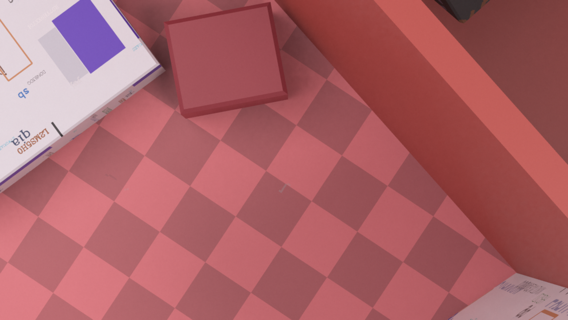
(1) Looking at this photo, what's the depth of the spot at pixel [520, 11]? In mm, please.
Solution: 588
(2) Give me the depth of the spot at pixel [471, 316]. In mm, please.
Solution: 555
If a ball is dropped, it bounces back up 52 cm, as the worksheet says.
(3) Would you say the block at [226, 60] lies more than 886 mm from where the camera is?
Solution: Nope.
